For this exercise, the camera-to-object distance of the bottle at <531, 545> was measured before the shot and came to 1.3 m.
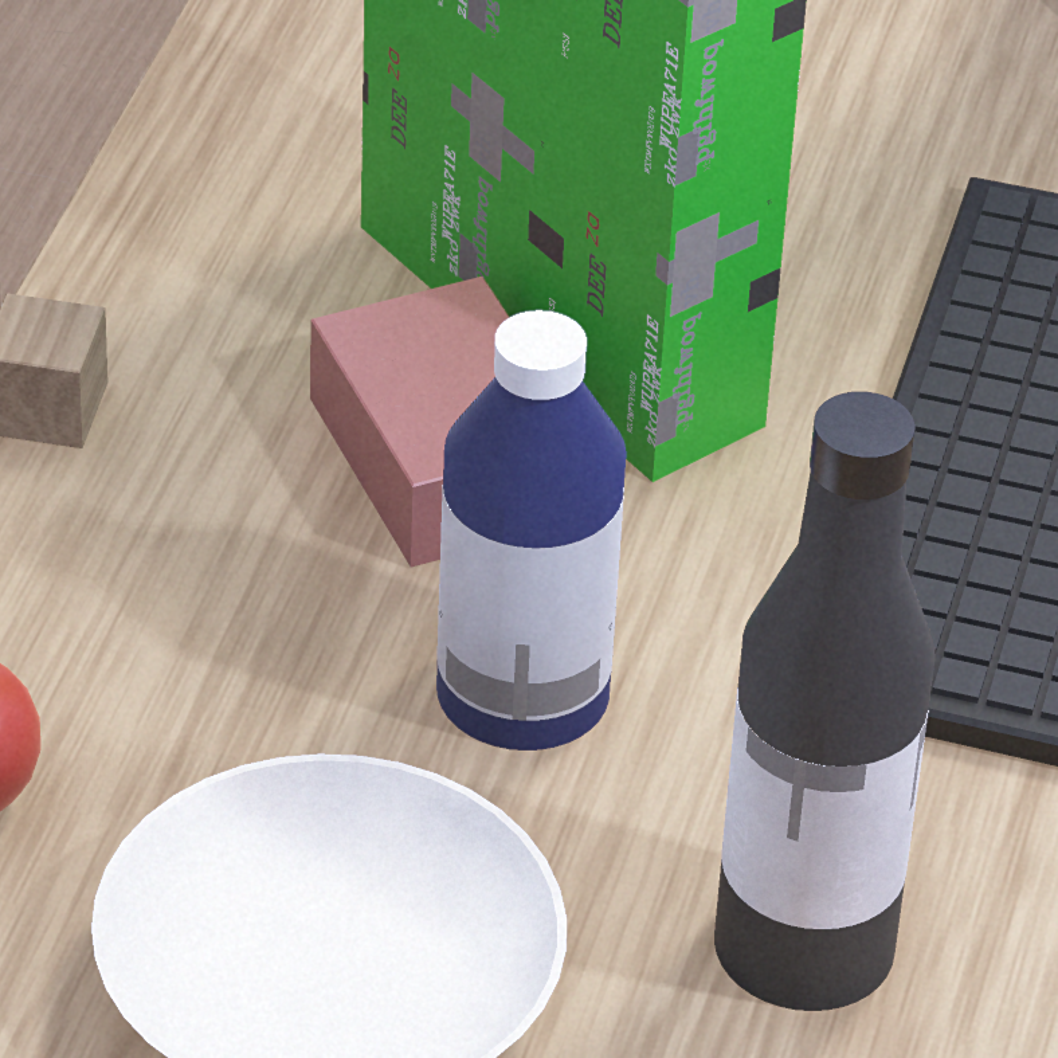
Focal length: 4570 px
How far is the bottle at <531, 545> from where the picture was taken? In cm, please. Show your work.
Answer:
Distance from the camera = 130.0 cm (your figure)
No estimate is needed, so the answer is 130.0 cm.
